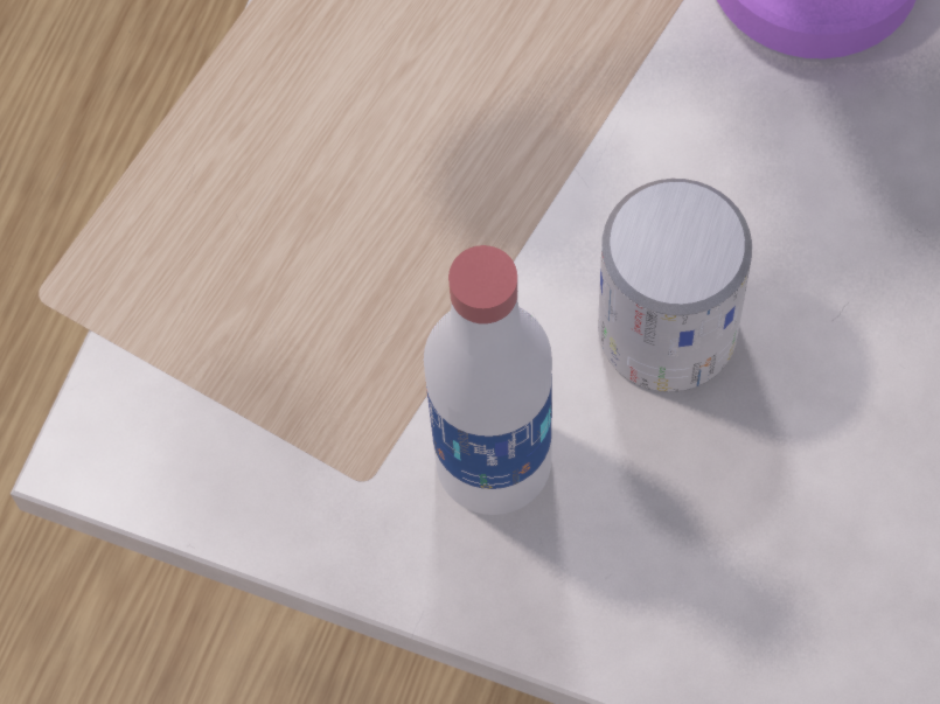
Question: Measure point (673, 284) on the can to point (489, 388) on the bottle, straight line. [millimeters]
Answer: 123 millimetres

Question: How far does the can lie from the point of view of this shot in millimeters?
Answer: 1192 millimetres

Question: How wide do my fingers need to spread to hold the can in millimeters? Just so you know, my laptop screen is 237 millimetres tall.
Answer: 71 millimetres

